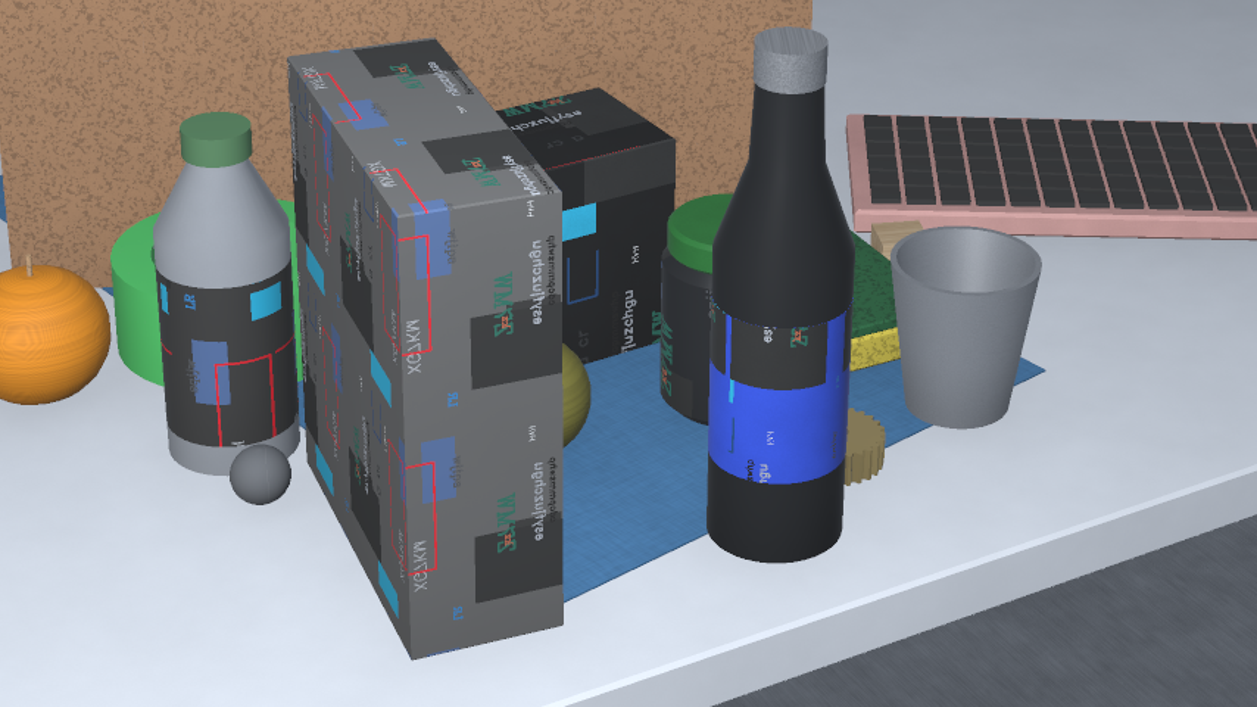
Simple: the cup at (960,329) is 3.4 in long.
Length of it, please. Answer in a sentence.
The true length of the cup at (960,329), not its pixel size, is 3.4 in.
